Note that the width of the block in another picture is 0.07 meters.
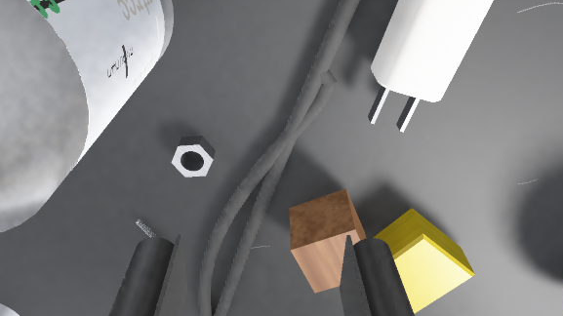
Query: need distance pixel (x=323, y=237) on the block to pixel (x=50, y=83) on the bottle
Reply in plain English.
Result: Somewhere around 0.129 meters.
